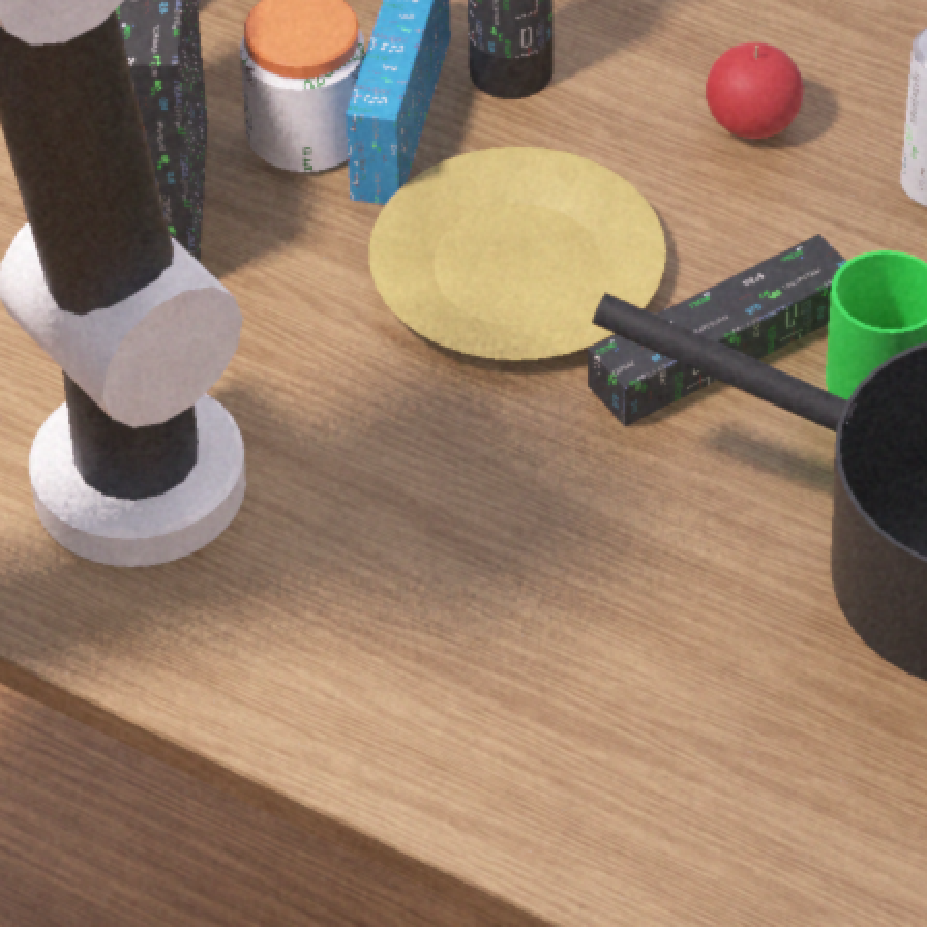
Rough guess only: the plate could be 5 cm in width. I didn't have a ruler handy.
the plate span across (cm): 20
